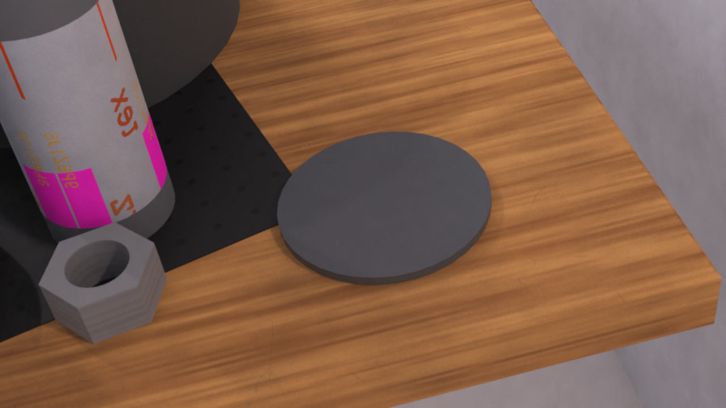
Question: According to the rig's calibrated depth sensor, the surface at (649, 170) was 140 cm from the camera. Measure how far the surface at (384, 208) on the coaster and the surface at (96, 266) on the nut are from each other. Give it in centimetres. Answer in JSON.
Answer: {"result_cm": 15}

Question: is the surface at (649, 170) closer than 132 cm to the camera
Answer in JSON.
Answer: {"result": false}

